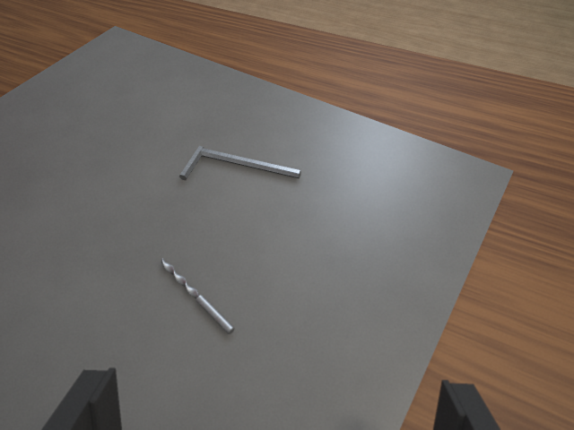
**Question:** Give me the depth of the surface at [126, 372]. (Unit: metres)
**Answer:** 0.19 metres

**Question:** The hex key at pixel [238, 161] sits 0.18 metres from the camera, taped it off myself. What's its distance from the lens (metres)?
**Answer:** 0.18 metres

